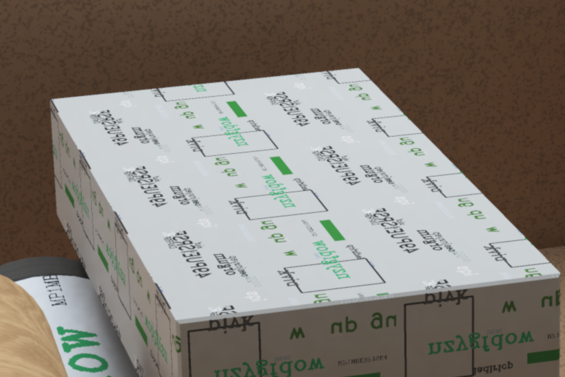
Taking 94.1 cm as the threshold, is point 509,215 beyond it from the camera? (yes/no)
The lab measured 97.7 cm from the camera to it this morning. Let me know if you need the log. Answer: yes
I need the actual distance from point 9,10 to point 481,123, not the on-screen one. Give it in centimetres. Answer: 18.2 cm
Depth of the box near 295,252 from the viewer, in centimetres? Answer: 72.3 cm
